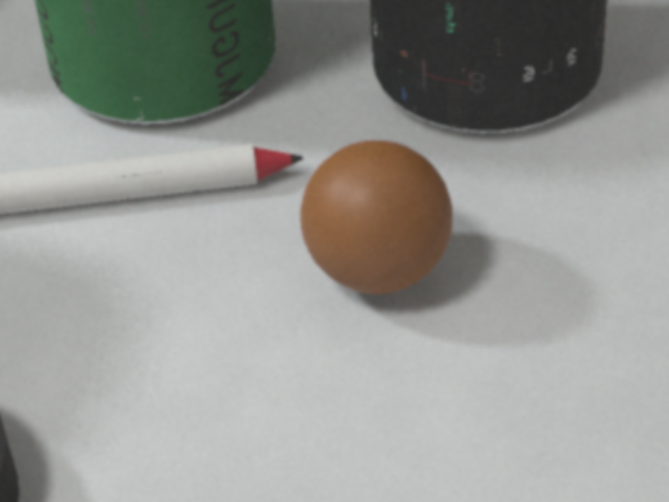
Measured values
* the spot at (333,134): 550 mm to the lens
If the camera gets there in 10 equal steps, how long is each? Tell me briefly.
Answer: Going by the figure you gave, it's 55 mm.
